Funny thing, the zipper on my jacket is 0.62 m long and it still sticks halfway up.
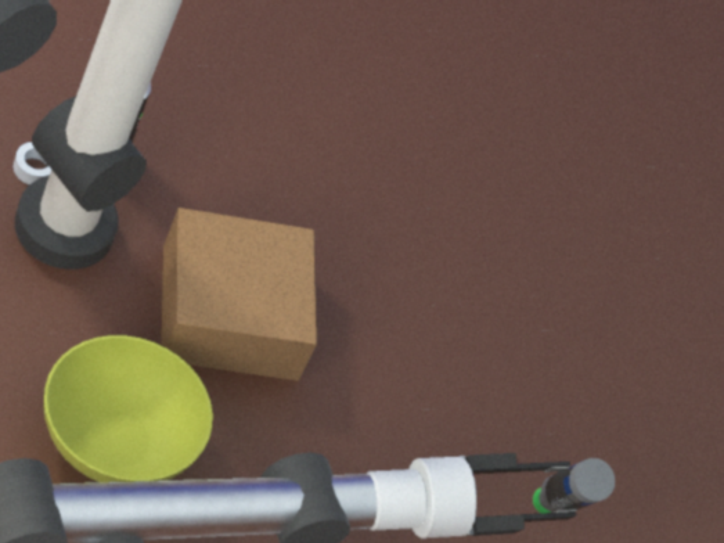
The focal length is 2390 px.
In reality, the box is 0.17 m wide.
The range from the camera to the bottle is 2.52 m.
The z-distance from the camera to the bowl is 2.65 m.
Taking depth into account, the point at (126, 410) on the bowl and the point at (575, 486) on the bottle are 0.51 m apart.
